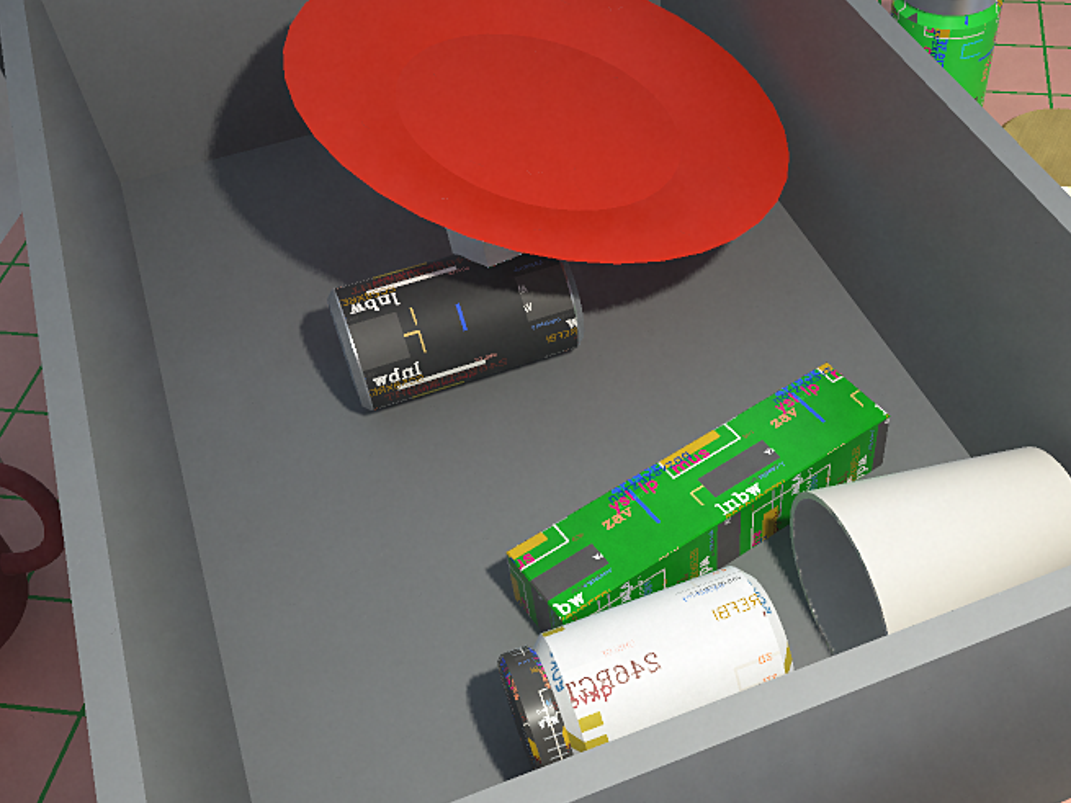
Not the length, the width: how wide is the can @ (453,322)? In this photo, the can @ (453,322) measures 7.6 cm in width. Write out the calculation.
Actual size ≈ 7.6 cm (as stated)
No estimate is needed, so the answer is 7.6 cm.
